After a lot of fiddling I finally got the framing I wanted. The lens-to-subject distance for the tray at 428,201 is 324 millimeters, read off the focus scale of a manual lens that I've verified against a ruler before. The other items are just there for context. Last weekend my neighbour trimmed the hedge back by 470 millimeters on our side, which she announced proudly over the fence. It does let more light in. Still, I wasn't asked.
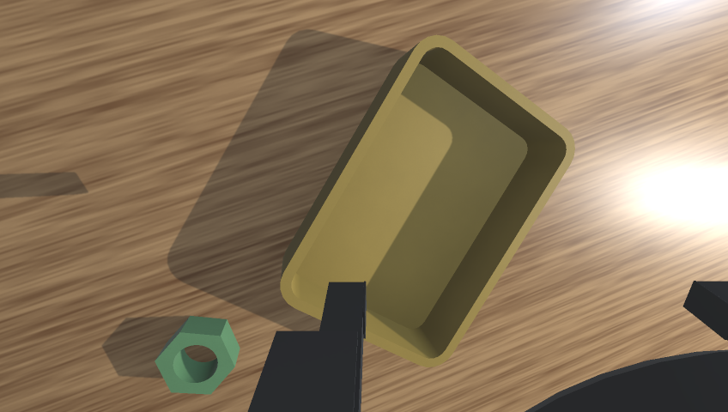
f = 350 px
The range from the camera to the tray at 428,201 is 324 millimeters.
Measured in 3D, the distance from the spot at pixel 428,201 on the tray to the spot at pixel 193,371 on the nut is 256 millimeters.
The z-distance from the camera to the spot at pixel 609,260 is 381 millimeters.
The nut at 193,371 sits 299 millimeters from the camera.
